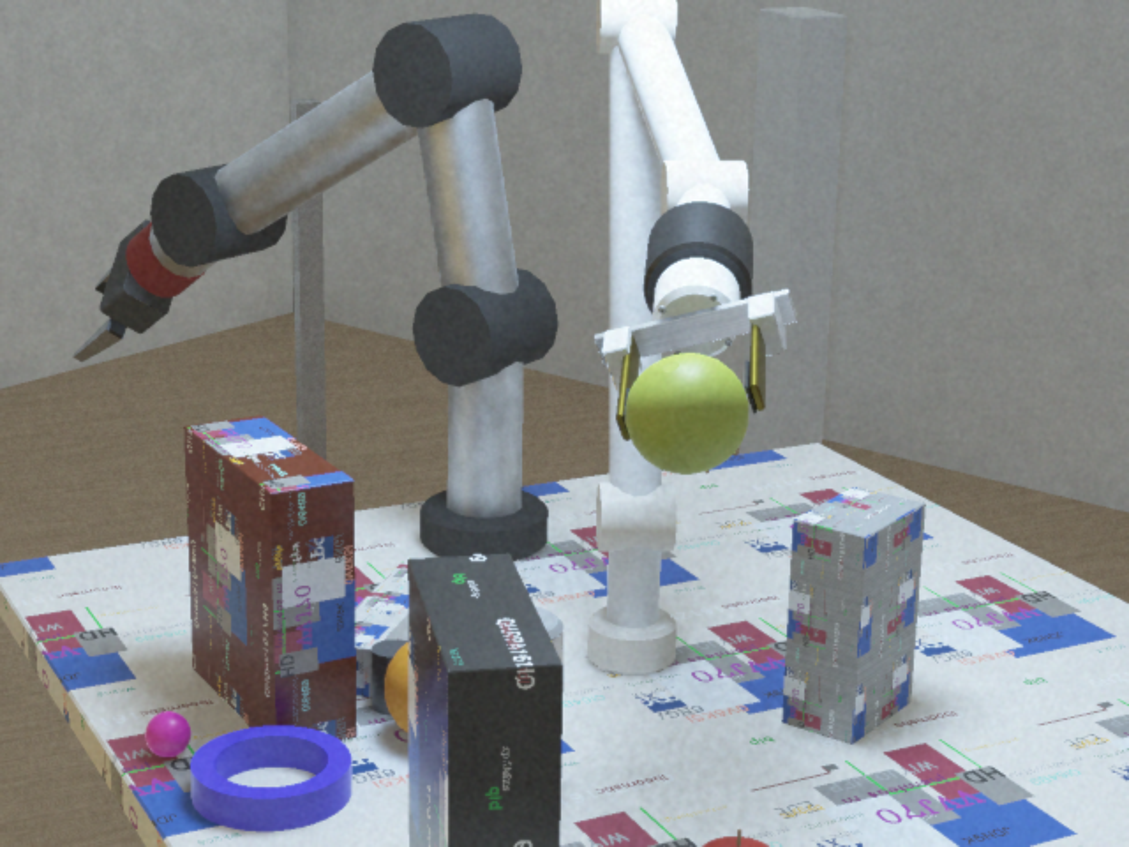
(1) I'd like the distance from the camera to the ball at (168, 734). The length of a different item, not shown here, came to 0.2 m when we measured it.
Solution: around 1.45 m
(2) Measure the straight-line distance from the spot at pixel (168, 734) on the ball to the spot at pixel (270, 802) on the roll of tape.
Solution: around 0.12 m
